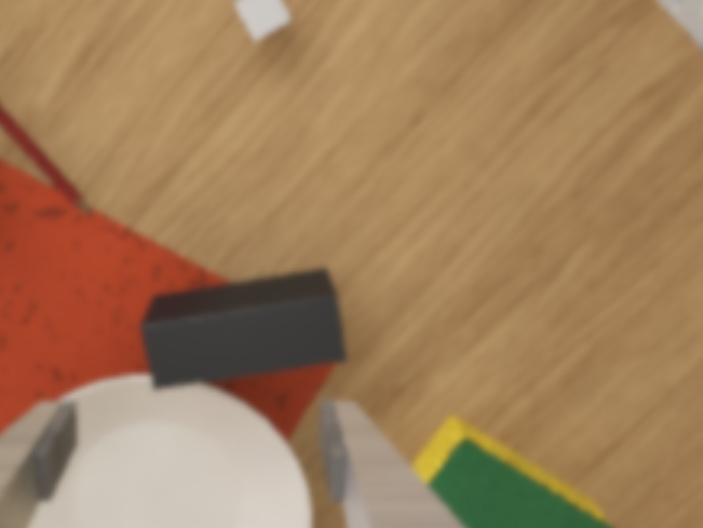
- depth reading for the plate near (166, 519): 421 mm
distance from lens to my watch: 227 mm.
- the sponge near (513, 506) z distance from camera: 421 mm
